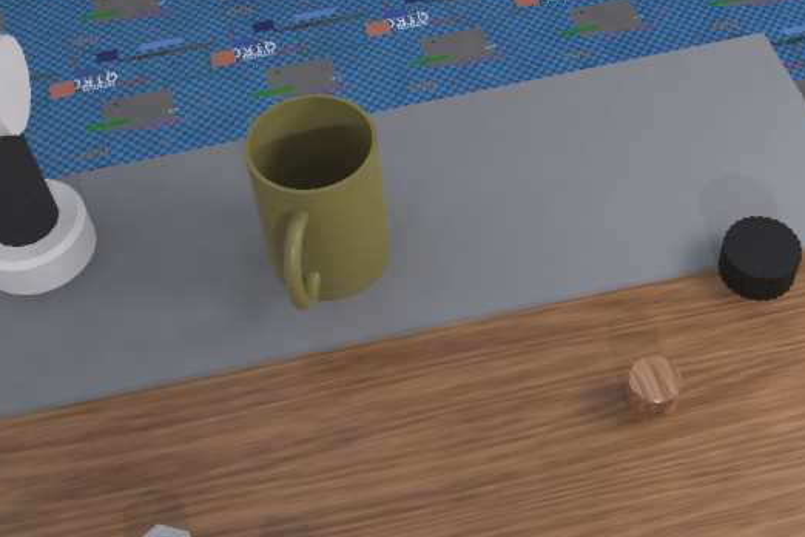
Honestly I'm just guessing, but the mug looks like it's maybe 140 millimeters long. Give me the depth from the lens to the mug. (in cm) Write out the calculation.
Physical size ≈ 13.2 cm
Edge pixels: (298, 95), (348, 296)
Size in pixels = √((348 - 298)² + (296 - 95)²) = 207 px
Focal length ≈ 1190 px
Distance = focal length × physical size / size in pixels = 1190 × 13.2 / 207 = 75.9 cm
